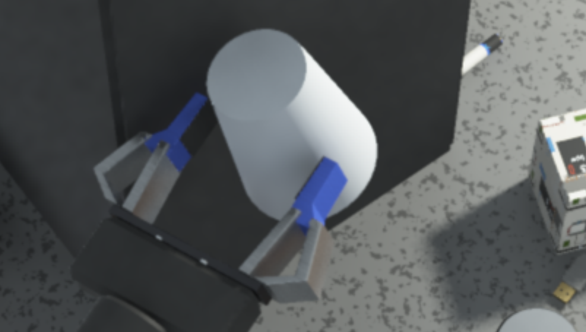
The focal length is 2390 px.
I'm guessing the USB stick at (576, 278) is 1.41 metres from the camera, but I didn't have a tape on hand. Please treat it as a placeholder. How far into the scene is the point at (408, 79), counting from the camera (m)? 1.65 metres
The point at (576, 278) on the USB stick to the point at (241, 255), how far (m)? 0.25 metres
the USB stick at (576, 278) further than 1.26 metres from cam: Yes
